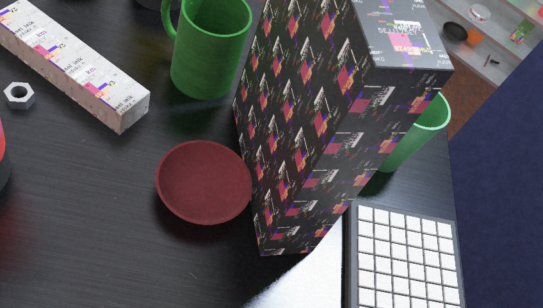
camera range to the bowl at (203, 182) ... 0.58 m.
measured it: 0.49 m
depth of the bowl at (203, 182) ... 0.49 m.
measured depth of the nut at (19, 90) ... 0.49 m.
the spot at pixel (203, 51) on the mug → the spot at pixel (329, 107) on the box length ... 0.2 m.
